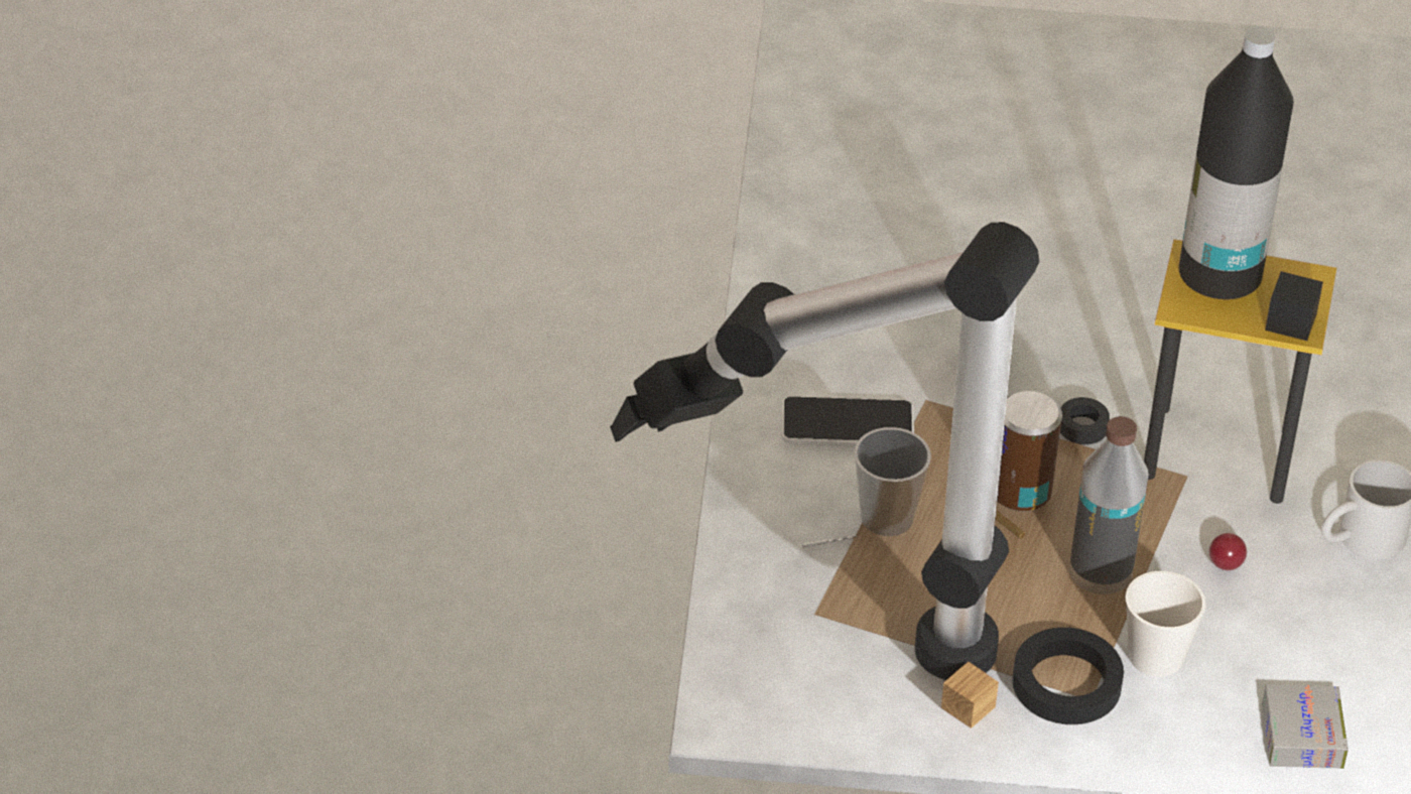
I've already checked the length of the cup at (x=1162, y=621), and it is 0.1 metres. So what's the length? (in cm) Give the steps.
Physical size ~ 10.0 cm (from the question)
No estimate is needed, so the answer is 10.0 cm.
